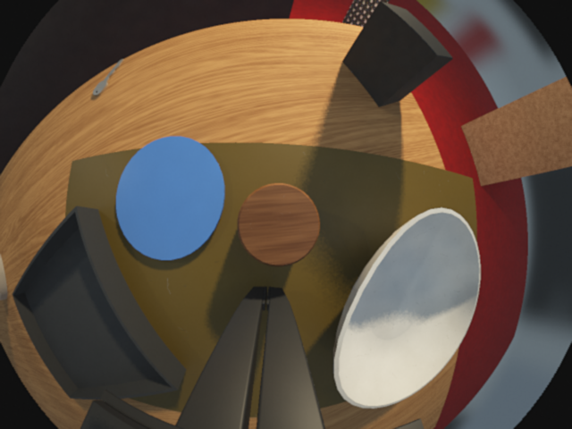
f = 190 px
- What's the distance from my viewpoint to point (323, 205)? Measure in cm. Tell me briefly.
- About 13.7 centimeters.
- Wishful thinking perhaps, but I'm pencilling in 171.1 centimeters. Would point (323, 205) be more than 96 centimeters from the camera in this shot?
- No
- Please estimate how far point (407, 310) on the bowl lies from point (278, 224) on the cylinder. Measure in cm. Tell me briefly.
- My estimate is 15.2 centimeters.
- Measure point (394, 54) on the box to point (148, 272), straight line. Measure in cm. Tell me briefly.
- 25.4 centimeters or so.
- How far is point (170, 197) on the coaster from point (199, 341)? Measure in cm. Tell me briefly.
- Straight line: 10.7 centimeters.
